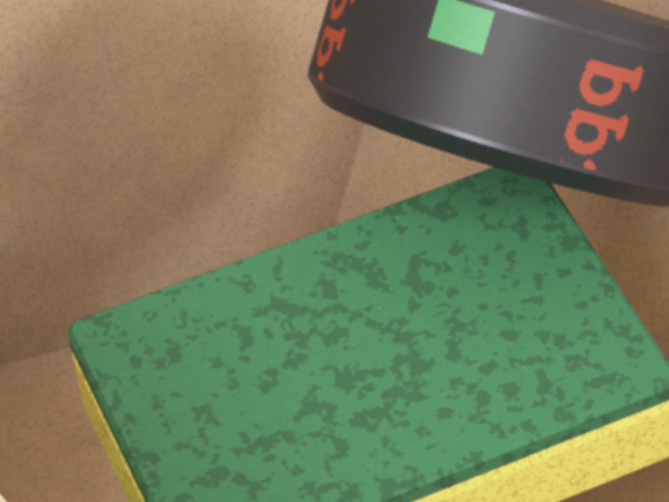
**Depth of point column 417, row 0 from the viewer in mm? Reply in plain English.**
Seen from the camera, point column 417, row 0 lies at a depth of 579 millimeters.

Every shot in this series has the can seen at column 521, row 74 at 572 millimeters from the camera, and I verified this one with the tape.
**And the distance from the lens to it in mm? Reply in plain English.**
The camera is separated from the can seen at column 521, row 74 by 572 millimeters.

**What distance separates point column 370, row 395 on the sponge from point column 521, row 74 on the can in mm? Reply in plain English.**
The 3D distance between point column 370, row 395 on the sponge and point column 521, row 74 on the can comes to 69 millimeters.

